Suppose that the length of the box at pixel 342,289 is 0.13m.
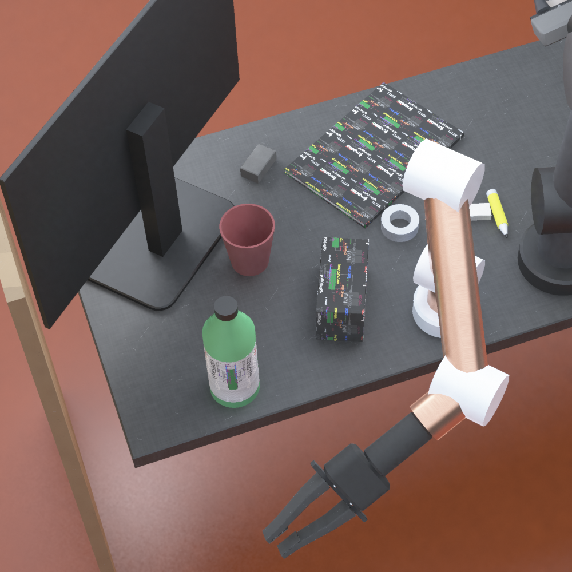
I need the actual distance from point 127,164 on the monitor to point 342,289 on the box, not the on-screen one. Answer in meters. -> 0.3m.
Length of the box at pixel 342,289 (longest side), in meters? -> 0.13m.
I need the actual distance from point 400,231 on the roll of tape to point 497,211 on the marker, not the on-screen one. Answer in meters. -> 0.14m.
